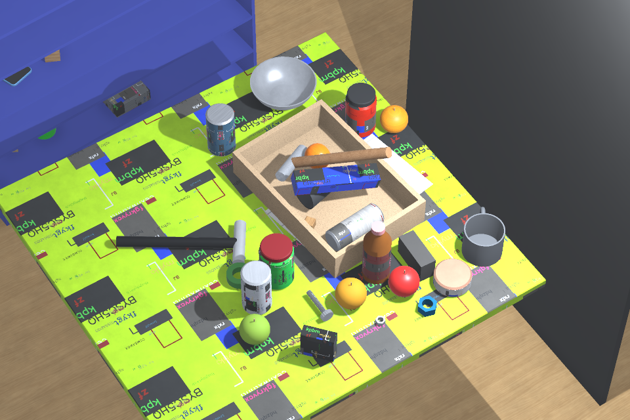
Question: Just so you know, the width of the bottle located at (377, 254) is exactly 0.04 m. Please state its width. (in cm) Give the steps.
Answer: Physical size: about 4.0 cm (your figure)
There's nothing to calculate: the width is 4.0 cm.
